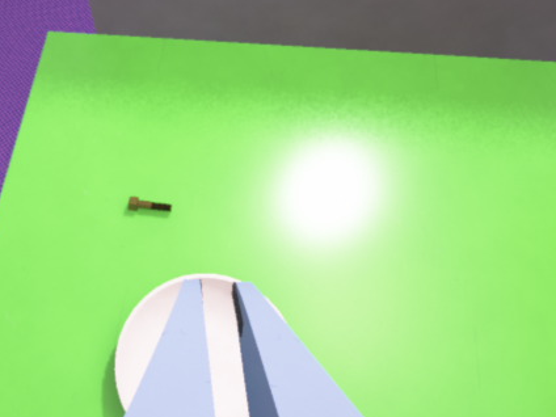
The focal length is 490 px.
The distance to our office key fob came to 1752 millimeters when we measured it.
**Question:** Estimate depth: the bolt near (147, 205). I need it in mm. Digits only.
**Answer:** 415

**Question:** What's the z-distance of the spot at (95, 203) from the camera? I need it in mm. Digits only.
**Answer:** 417

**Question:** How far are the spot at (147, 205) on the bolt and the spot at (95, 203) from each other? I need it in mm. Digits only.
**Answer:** 50

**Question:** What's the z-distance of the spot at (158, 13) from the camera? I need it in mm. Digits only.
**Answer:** 702

